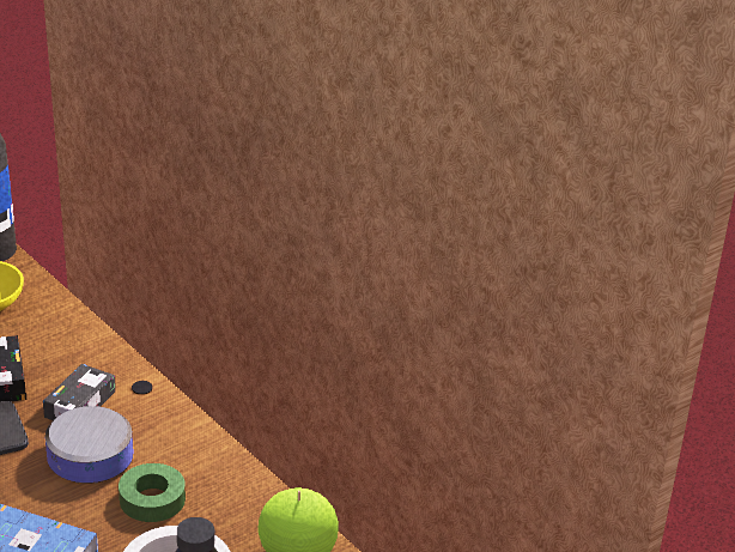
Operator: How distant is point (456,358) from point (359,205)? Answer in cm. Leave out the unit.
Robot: 21
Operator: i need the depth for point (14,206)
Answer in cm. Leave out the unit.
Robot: 315
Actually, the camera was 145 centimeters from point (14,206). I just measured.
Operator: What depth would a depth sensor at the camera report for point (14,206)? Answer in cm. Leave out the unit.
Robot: 145
